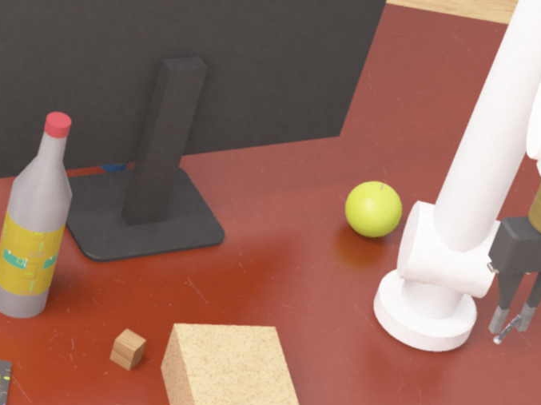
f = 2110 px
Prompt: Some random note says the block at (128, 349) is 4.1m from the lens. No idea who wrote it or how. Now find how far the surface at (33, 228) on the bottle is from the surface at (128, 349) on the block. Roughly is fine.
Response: ~0.2m

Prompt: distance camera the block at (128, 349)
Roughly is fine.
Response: ~2.7m

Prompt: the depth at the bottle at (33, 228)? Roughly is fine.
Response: ~2.6m

